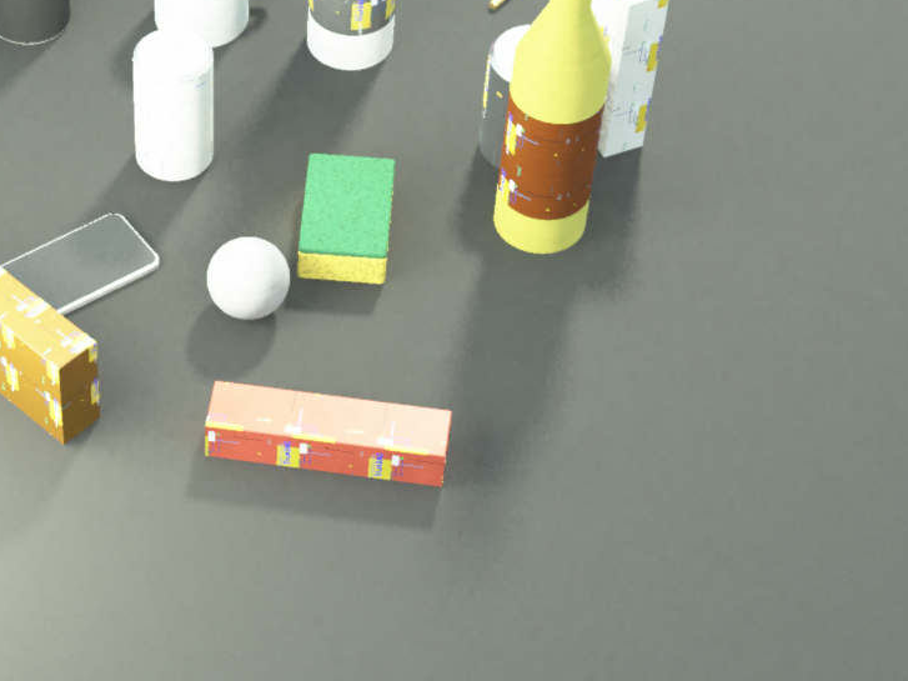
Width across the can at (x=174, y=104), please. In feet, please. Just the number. 0.2
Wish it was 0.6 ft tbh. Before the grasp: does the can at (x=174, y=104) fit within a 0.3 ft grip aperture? Yes
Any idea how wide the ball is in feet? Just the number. 0.2
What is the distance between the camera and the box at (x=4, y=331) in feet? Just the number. 6.7
